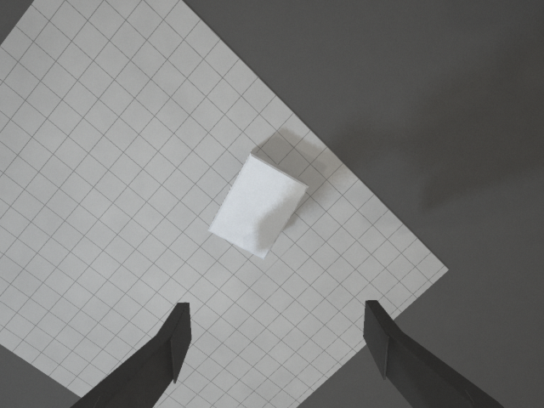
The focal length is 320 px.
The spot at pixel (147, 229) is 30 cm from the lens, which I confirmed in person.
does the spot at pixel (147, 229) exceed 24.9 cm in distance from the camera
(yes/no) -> Yes.
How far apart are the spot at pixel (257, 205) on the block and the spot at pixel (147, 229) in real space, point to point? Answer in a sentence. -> Taking depth into account, the spot at pixel (257, 205) on the block and the spot at pixel (147, 229) are 11.8 cm apart.
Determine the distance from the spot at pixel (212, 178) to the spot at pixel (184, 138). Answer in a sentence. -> Measured point to point, the spot at pixel (212, 178) and the spot at pixel (184, 138) are 4.3 cm apart.
